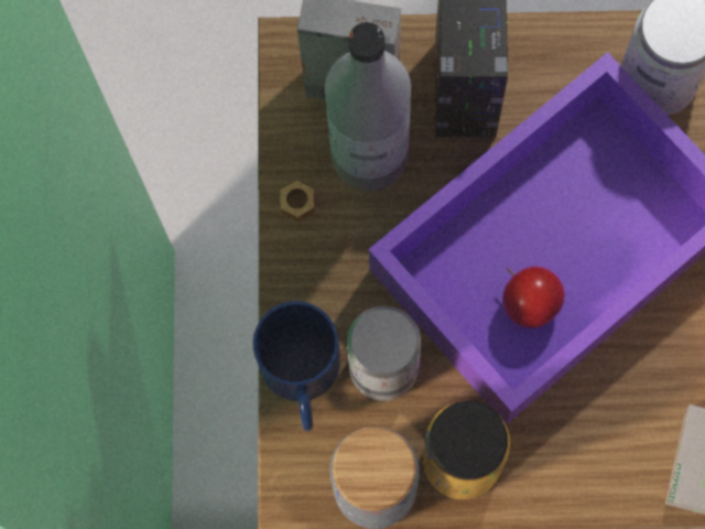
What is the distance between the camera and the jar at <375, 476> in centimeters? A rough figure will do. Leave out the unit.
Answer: 149
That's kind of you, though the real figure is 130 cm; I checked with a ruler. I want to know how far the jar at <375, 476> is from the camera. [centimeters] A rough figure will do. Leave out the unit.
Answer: 130
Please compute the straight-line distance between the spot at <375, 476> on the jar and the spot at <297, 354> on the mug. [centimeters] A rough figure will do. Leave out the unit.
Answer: 18
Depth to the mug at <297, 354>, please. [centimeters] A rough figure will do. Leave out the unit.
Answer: 144
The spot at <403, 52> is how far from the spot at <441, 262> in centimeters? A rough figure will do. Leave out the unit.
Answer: 19
